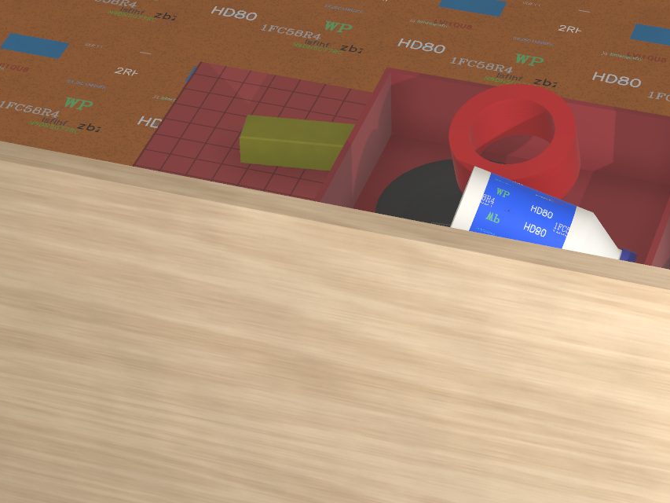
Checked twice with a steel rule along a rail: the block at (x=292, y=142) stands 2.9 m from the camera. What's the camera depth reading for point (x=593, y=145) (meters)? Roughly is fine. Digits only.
2.9
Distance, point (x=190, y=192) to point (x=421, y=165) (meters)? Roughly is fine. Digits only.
0.8
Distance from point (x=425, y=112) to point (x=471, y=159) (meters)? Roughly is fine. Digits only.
0.2
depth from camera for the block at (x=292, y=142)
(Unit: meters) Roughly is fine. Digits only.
2.9
